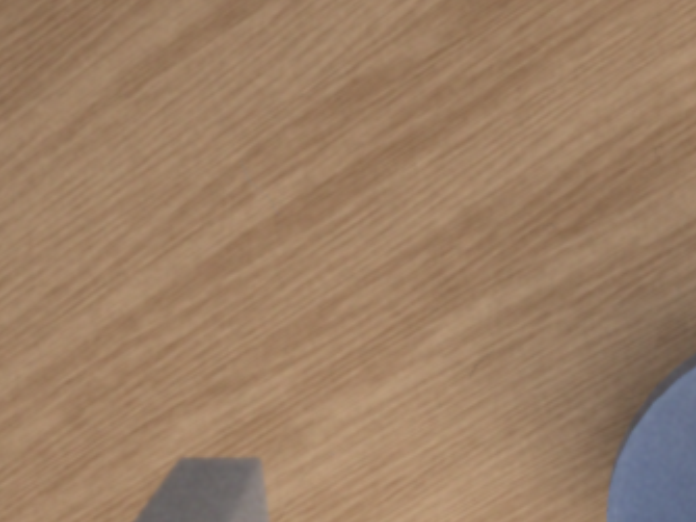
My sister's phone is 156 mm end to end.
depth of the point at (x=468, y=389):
341 mm
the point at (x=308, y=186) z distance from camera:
327 mm
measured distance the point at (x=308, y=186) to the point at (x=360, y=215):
22 mm
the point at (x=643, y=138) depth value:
301 mm
